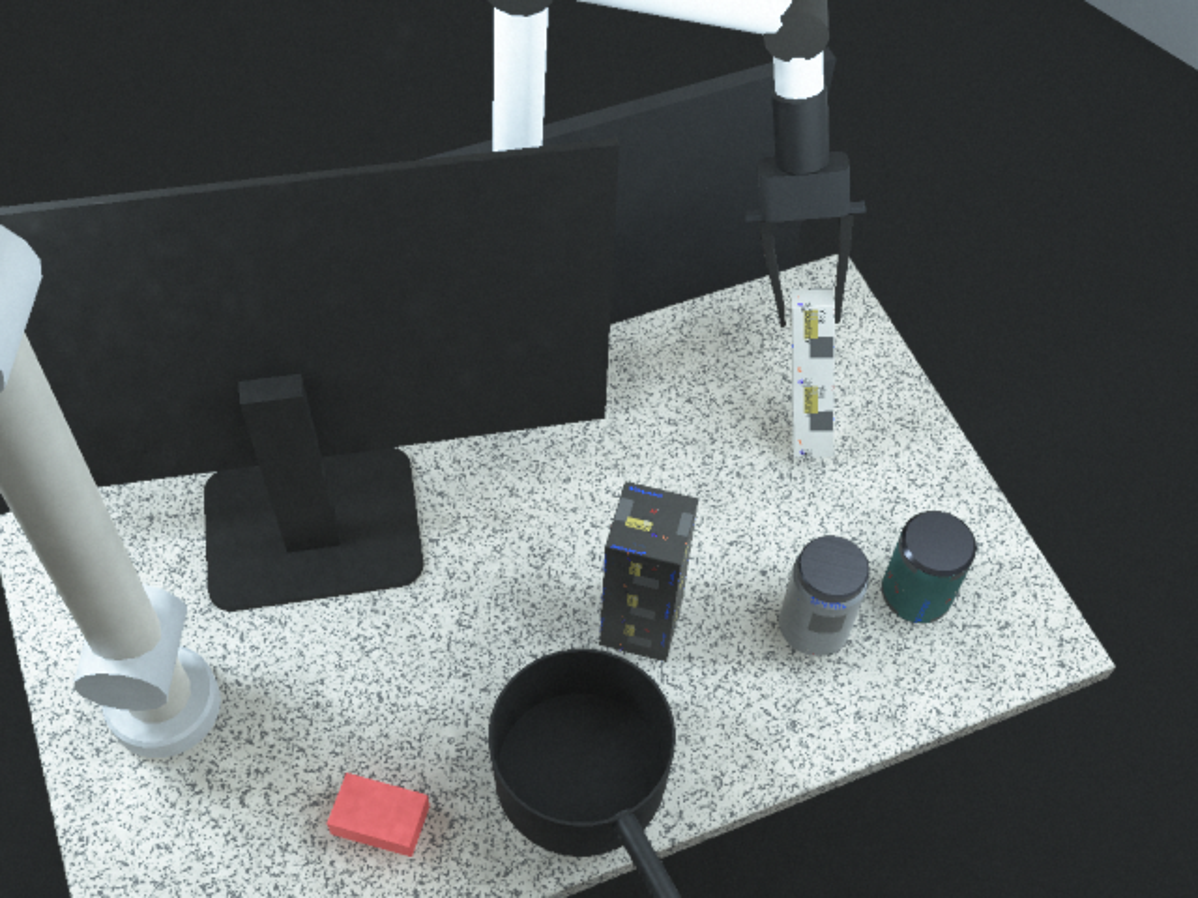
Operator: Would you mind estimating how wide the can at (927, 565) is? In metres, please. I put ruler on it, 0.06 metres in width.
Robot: 0.06
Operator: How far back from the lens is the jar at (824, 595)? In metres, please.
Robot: 1.17
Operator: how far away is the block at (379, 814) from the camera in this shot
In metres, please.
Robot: 1.14
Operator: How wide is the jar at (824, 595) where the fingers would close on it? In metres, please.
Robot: 0.06
